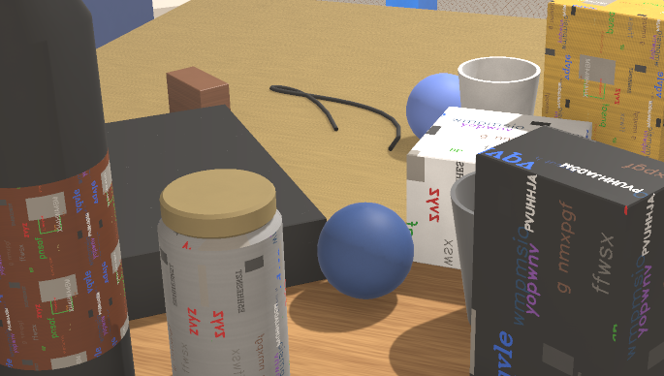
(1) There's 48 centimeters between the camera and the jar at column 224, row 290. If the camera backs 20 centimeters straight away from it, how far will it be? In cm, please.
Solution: 68 centimeters.
